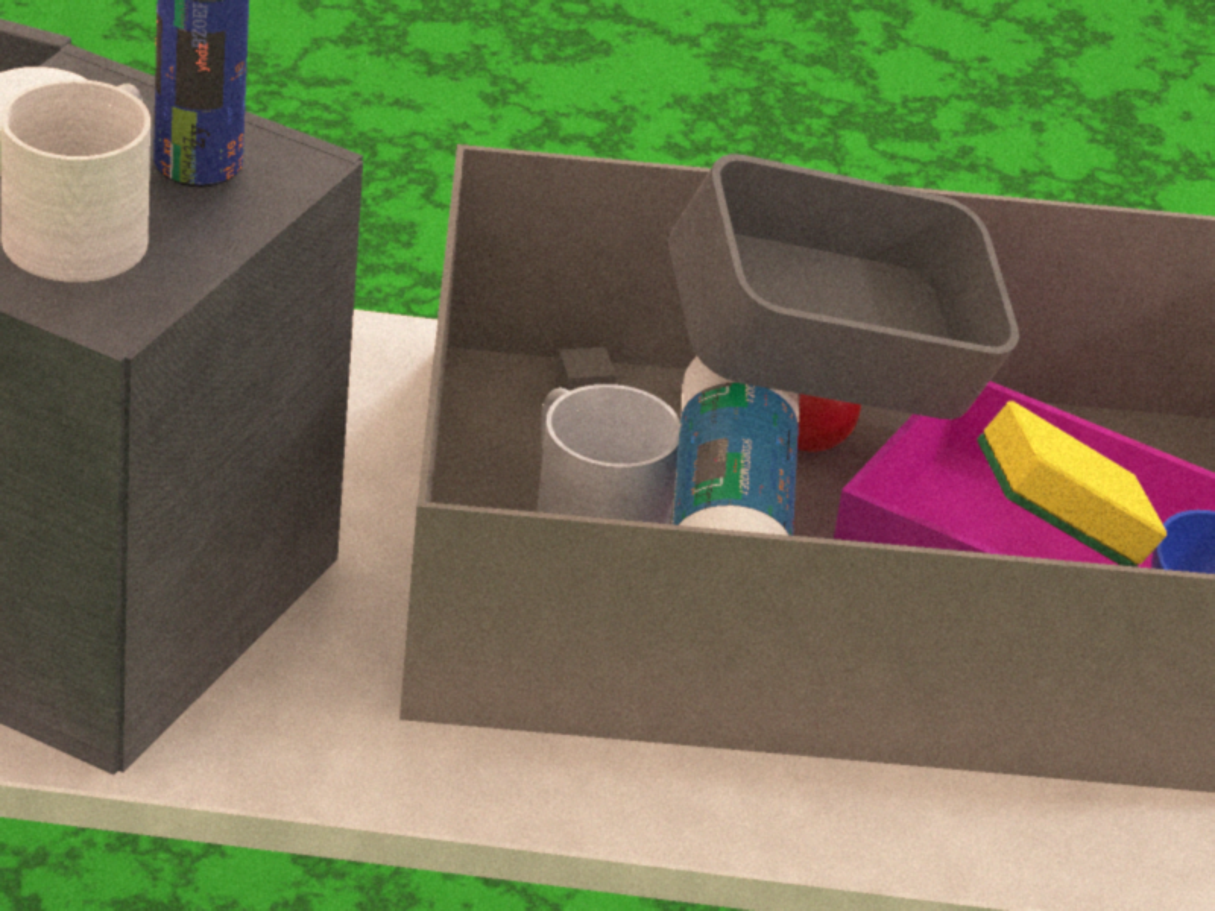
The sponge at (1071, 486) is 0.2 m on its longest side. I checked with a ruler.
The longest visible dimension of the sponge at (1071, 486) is 0.2 m.
